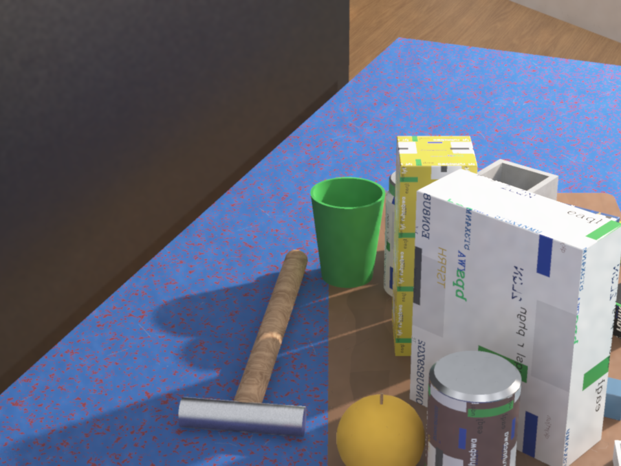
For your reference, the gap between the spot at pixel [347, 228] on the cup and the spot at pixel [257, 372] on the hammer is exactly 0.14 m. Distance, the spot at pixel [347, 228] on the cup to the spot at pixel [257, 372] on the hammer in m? 0.14
